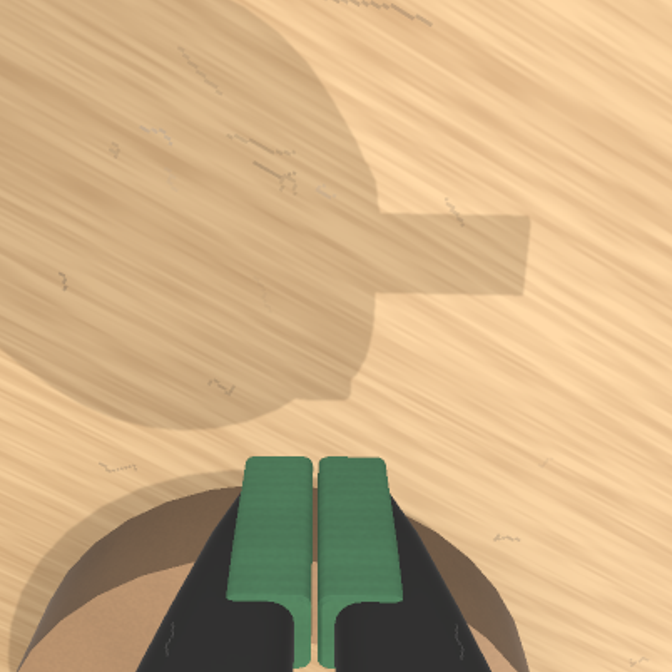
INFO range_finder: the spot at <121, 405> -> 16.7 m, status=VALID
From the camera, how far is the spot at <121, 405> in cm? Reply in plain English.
I think there's been a mix-up: it looks like 16.7 centimeters, not 16.7 m.
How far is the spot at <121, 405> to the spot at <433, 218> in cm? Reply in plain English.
Looks like 7.1 centimeters.
